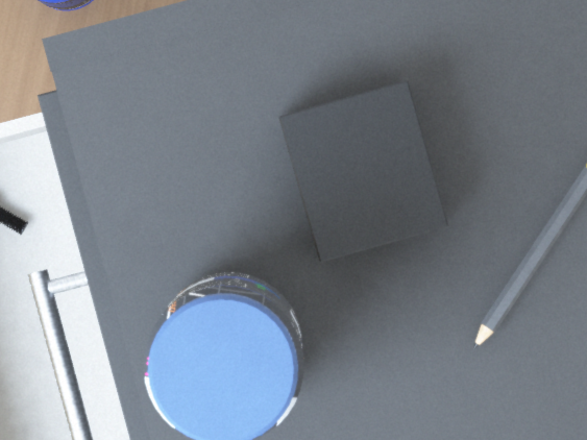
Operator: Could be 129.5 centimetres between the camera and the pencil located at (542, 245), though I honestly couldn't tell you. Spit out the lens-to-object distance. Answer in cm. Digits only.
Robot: 104.8
